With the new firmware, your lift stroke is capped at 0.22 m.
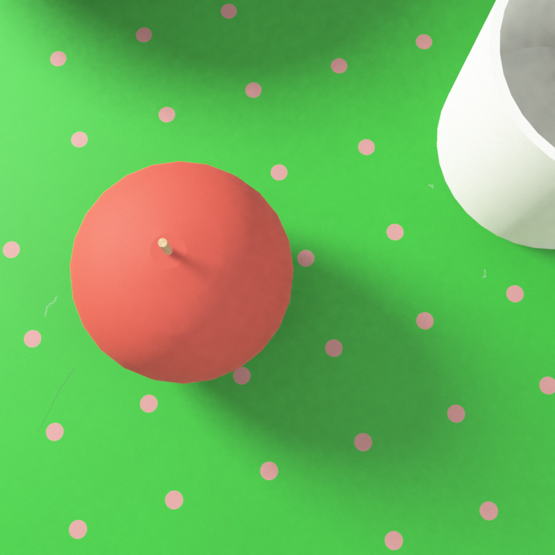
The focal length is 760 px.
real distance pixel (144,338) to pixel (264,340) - 0.04 m.
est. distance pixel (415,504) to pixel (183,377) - 0.1 m.
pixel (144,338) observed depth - 0.22 m.
